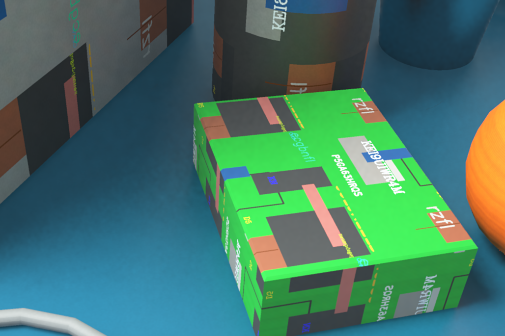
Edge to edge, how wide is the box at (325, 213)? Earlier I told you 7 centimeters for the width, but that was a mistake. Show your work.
Depth ≈ 24.8 cm
Opposite edges: (215, 224), (433, 186)
Size in pixels = √((433 - 215)² + (224 - 186)²) = 221 px
Focal length ≈ 750 px
Actual size = depth × size in pixels / focal length = 24.8 × 221 / 750 = 7.3 cm
